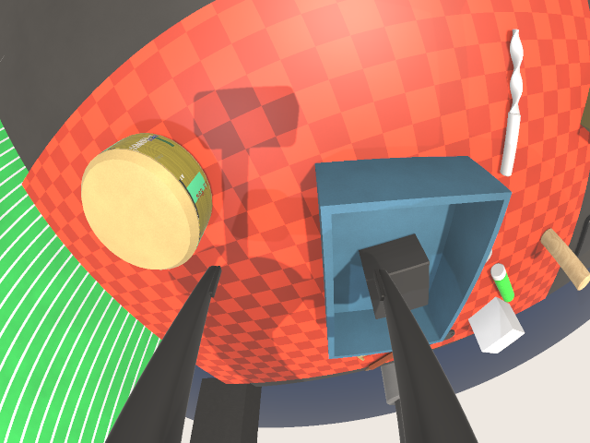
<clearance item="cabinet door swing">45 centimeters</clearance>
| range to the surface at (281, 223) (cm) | 17 |
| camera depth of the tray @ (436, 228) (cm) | 16.7 |
